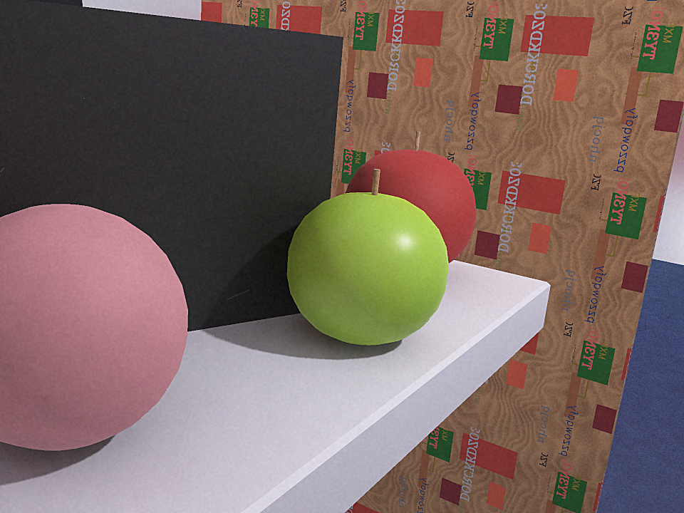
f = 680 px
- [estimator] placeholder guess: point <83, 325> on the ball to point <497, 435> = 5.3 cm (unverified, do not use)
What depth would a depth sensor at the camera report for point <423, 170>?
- 34.7 cm
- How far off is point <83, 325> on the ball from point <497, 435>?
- 72.6 cm
